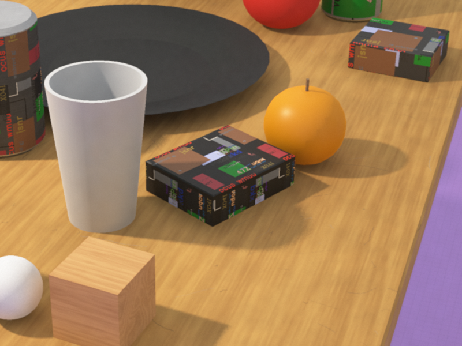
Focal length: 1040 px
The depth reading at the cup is 28 inches.
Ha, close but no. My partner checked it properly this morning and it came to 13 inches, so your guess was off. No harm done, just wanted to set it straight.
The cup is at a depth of 13 inches.
